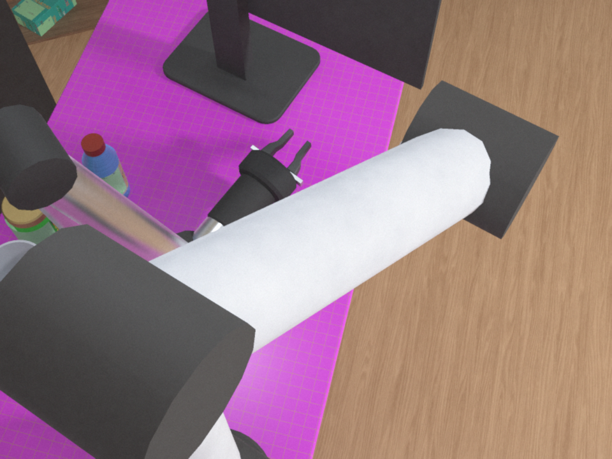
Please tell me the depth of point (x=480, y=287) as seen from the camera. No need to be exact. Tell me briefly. It's 1.98 meters away.
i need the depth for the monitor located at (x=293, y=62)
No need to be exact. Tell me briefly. The depth is 1.22 meters.
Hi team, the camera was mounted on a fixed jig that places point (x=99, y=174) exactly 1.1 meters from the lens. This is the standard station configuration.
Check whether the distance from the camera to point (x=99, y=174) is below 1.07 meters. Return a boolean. False
